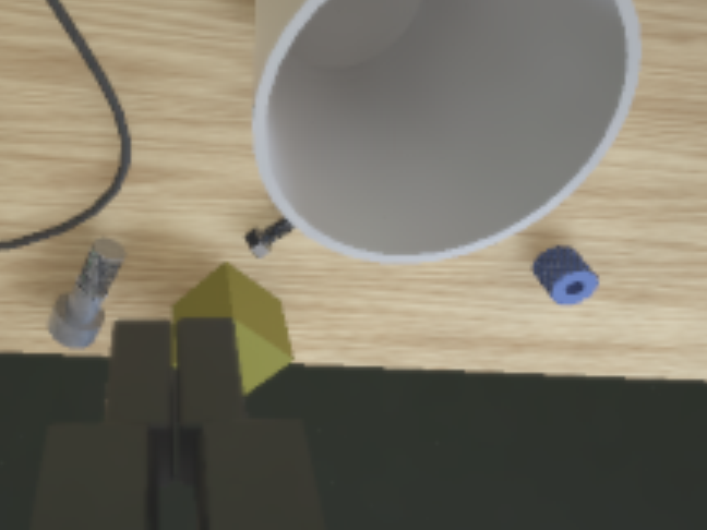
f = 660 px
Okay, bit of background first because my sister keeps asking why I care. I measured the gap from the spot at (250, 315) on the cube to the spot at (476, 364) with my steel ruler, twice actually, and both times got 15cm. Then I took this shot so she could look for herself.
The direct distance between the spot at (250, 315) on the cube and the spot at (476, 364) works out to 15cm.
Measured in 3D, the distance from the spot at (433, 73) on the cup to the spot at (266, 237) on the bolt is 10.3cm.
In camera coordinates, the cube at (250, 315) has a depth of 29.4cm.
